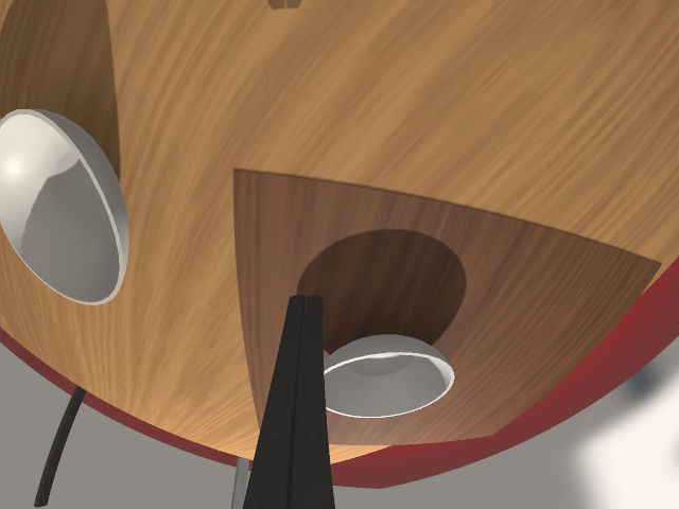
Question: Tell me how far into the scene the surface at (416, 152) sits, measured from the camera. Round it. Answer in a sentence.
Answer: It's 14 cm away.

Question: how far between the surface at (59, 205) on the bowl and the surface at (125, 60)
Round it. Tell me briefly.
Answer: Approximately 12 cm.

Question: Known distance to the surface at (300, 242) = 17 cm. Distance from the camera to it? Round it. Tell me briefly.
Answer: 17 cm from the camera.

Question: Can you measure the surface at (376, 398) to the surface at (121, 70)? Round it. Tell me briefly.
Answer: Straight line: 31 cm.

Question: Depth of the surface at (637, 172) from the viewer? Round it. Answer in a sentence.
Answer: It's 13 cm away.

